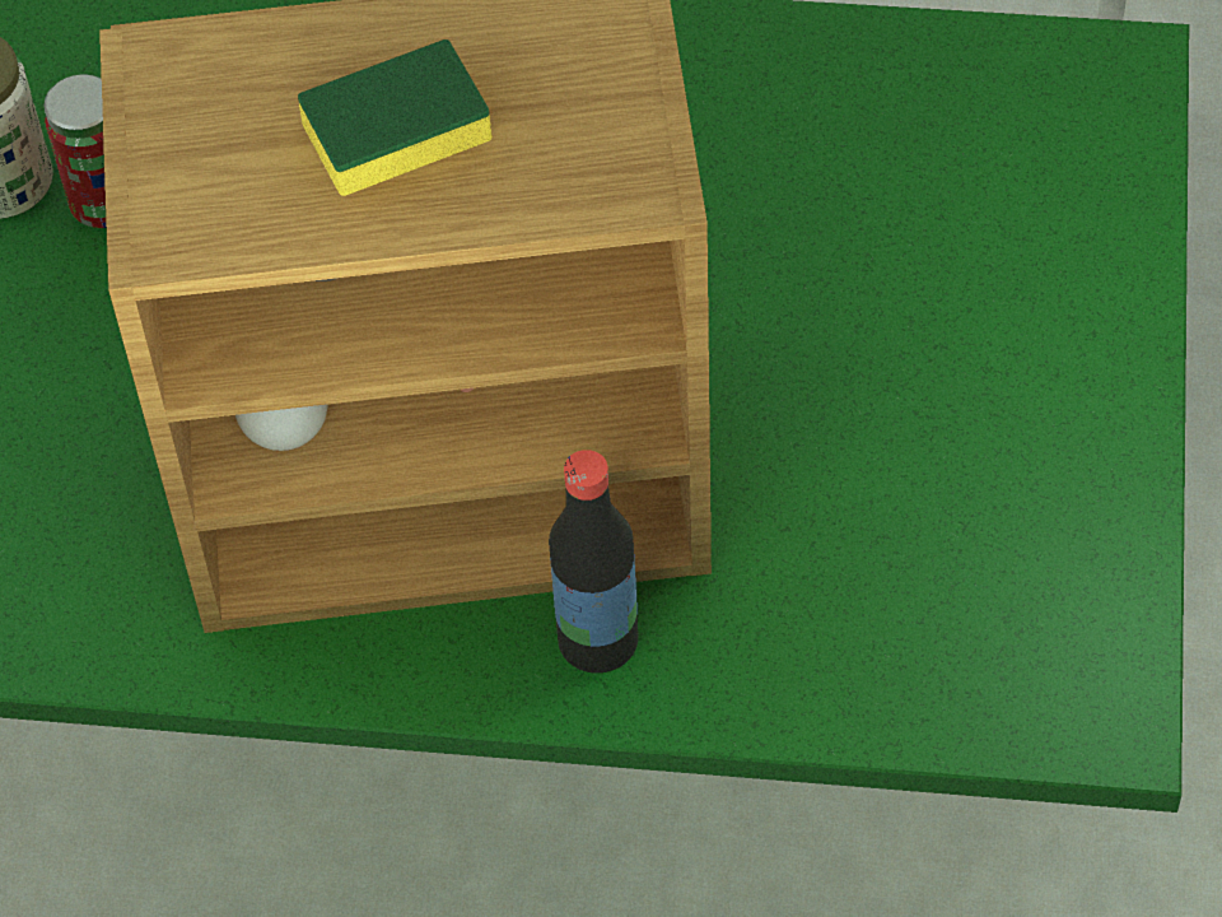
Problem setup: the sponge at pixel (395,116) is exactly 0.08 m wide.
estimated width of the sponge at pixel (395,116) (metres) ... 0.08
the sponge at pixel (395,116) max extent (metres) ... 0.12
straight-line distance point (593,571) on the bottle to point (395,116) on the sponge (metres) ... 0.39
